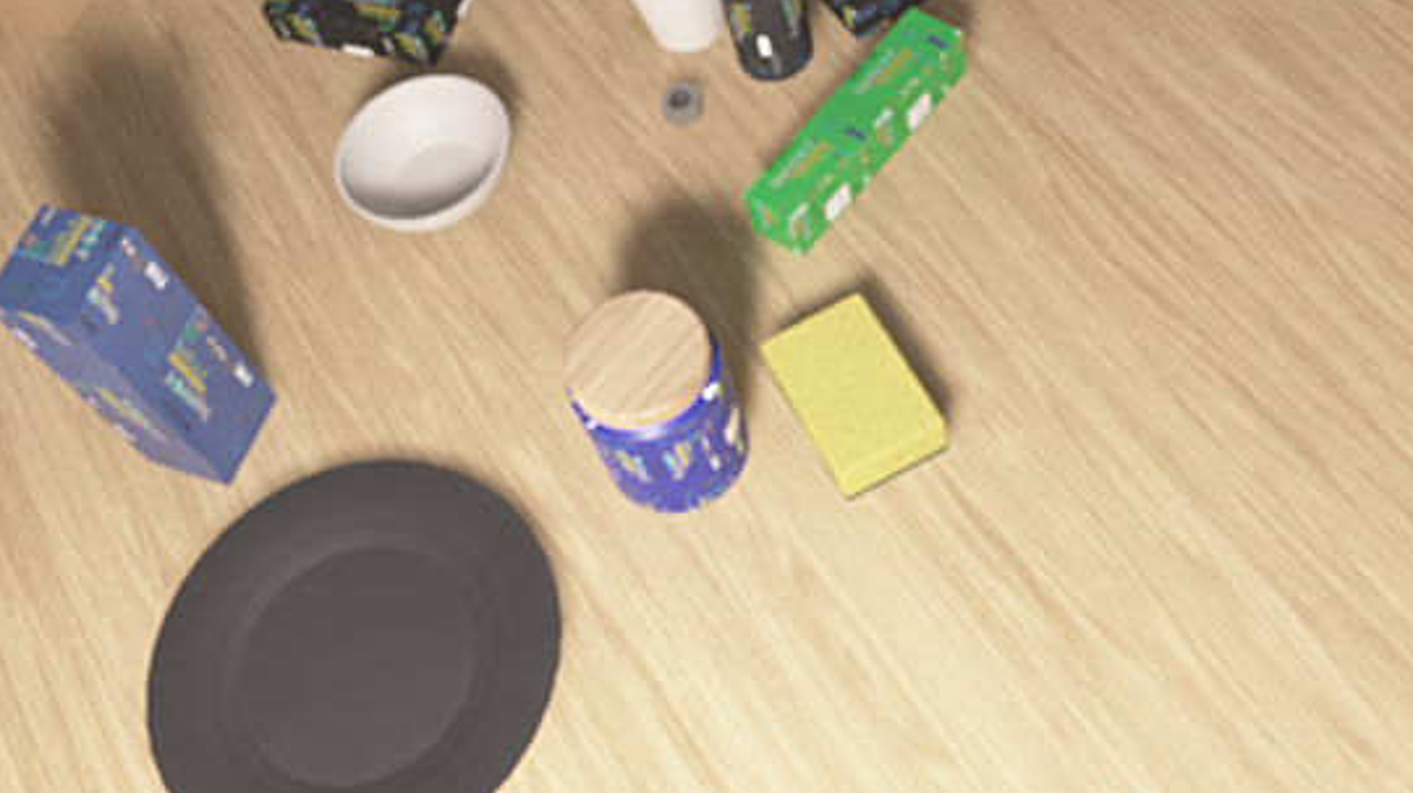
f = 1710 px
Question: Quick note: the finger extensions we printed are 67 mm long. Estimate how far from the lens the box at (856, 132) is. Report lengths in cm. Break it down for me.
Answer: Actual size ≈ 18.2 cm
Endpoints: (764, 235), (949, 27)
Size in the image = √((949 − 764)² + (235 − 27)²) = 278 px
Distance = focal length × actual size ÷ size in the image = 1710 × 18.2 ÷ 278 = 111.9 cm
